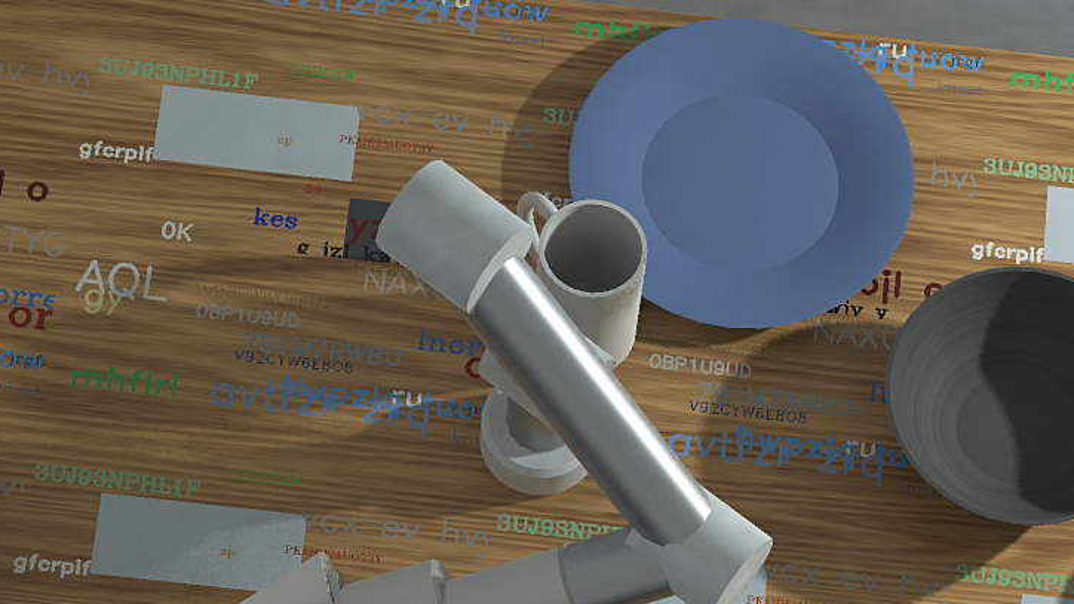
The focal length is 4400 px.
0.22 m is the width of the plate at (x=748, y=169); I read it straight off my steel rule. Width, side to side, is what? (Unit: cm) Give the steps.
Real span ≈ 22.0 cm (as stated)
Answer: 22.0 cm
